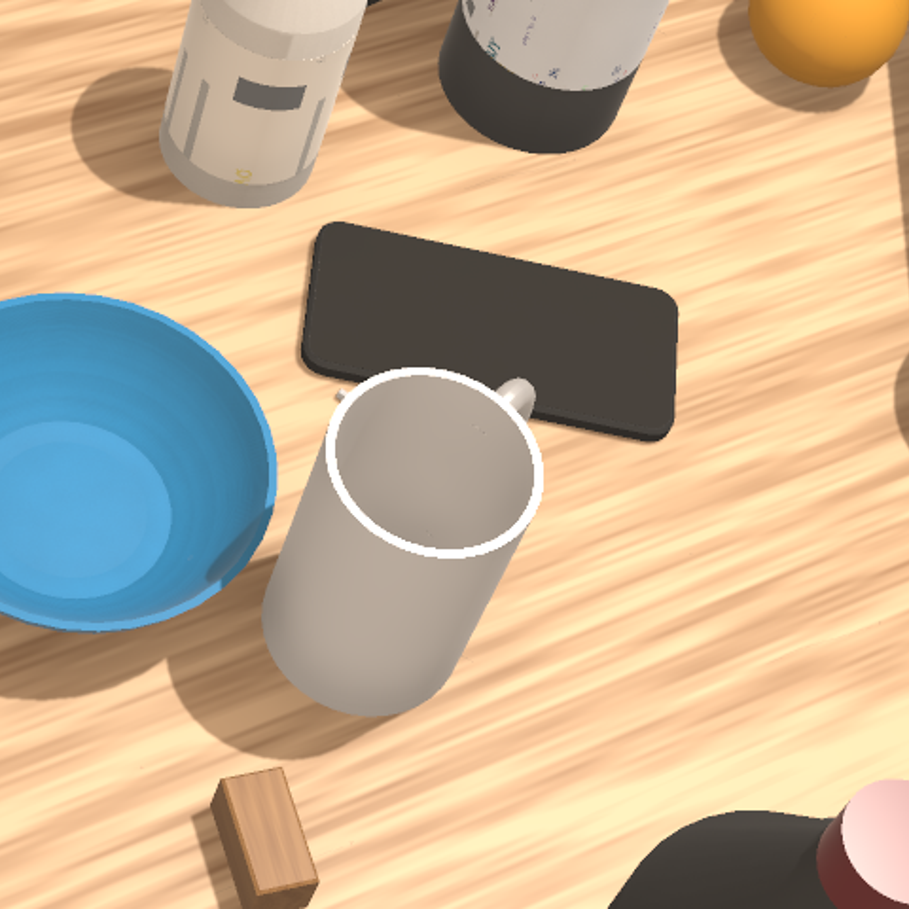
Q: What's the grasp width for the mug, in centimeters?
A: 6.9 cm
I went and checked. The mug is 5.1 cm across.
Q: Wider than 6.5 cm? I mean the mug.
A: no
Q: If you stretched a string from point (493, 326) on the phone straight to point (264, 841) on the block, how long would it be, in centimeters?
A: 17.8 cm
